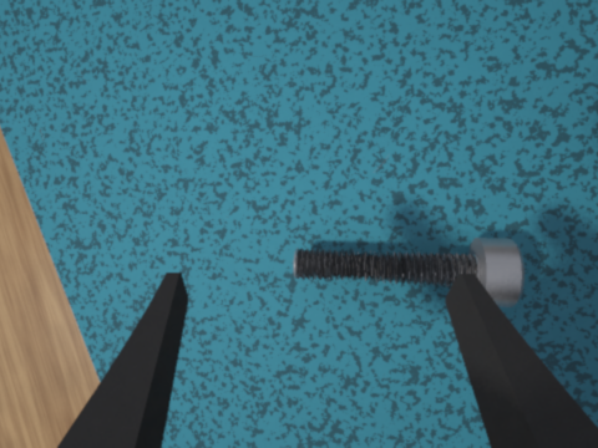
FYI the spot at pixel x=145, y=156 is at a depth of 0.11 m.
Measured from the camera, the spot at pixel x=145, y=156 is 0.11 m away.
